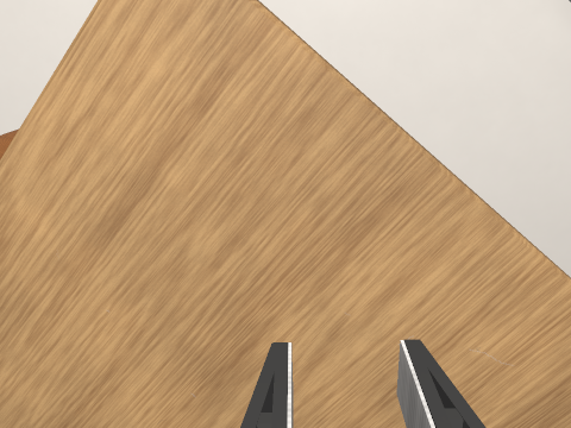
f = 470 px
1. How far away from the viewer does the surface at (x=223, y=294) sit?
about 0.221 metres
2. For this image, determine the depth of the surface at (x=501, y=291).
about 0.214 metres
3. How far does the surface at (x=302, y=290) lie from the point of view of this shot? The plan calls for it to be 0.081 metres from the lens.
about 0.218 metres
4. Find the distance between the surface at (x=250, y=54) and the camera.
about 0.181 metres
